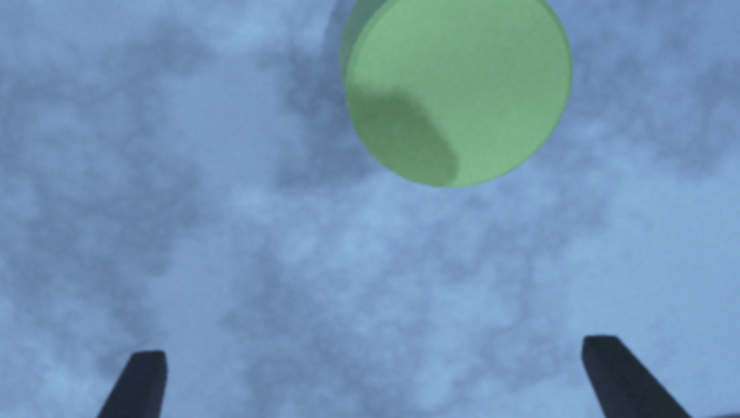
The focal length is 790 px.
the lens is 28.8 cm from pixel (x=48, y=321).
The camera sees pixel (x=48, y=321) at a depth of 28.8 cm.
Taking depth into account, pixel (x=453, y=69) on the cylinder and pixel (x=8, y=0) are 13.7 cm apart.
